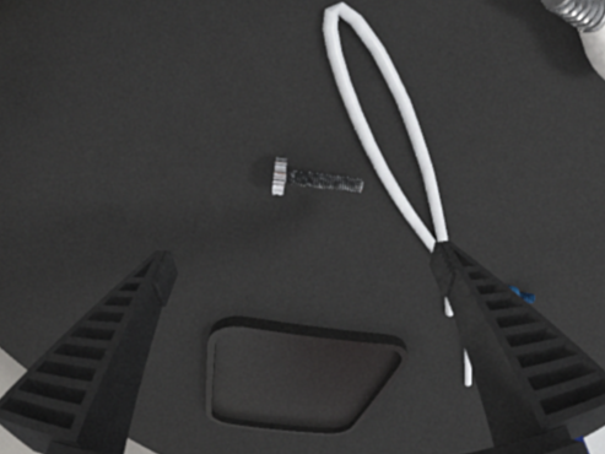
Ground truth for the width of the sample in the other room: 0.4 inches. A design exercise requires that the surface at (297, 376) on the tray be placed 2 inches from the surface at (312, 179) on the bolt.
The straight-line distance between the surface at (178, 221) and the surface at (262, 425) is 10 inches.
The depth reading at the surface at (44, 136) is 7 inches.
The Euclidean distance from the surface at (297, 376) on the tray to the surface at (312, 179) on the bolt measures 7 inches.
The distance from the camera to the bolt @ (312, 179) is 7 inches.
